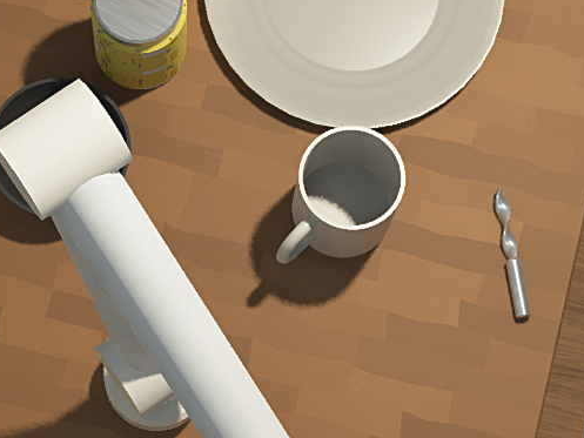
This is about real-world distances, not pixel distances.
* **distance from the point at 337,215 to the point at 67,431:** 0.28 m.
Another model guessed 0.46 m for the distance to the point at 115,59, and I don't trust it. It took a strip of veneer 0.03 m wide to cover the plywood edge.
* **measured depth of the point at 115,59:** 1.94 m.
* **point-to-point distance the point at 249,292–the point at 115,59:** 0.22 m.
